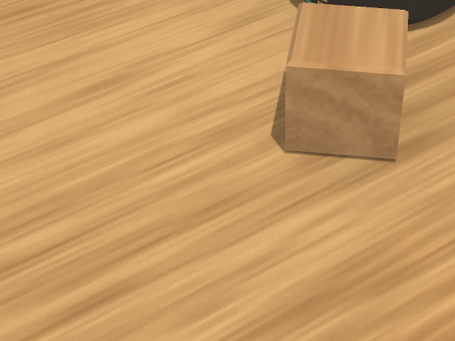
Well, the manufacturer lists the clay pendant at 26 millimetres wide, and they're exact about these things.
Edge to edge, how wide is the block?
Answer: Around 33 millimetres across.
